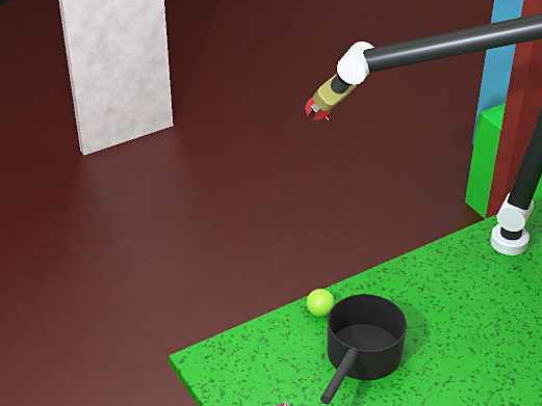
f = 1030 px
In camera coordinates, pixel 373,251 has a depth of 3.71 metres.
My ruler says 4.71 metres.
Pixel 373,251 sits 4.71 metres from the camera.
